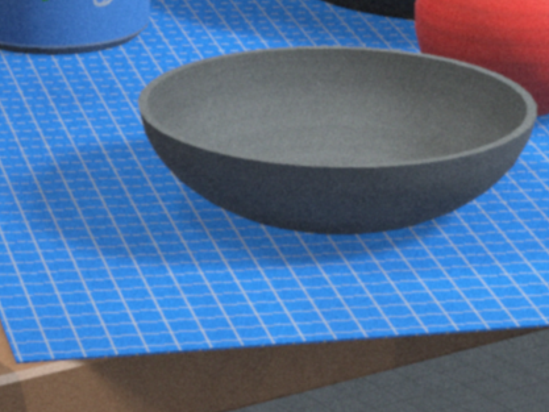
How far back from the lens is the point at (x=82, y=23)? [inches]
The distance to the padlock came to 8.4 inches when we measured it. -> 45
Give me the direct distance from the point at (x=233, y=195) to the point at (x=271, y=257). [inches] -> 0.9
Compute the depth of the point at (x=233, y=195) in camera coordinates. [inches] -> 37.1
